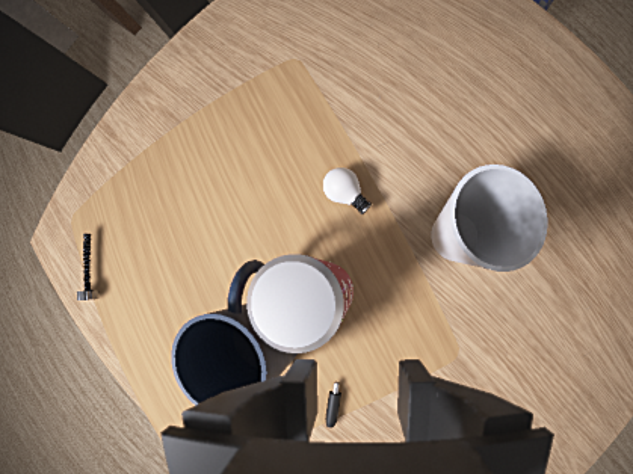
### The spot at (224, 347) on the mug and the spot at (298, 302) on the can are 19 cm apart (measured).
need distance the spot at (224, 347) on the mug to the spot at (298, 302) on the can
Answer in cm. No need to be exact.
19 cm

